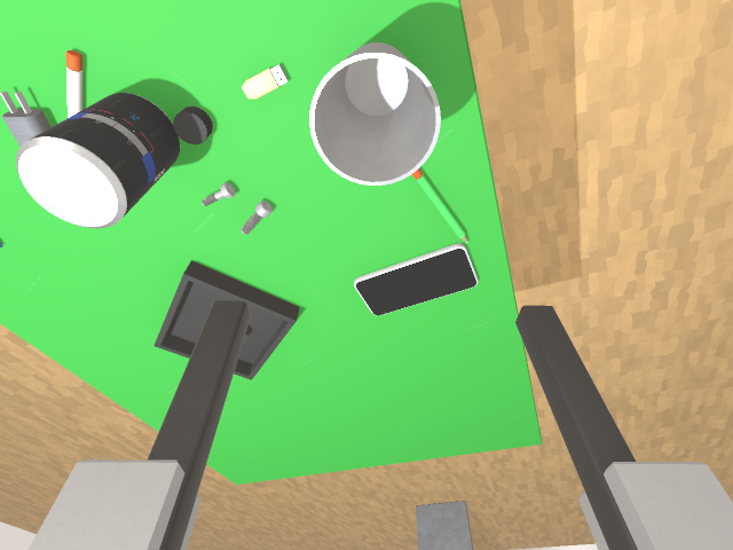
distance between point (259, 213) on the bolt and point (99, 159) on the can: 153 millimeters
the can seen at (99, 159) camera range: 268 millimeters
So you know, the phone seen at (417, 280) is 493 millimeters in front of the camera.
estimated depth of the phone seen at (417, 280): 493 millimeters
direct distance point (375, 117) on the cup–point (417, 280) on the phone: 211 millimeters
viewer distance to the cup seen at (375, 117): 363 millimeters
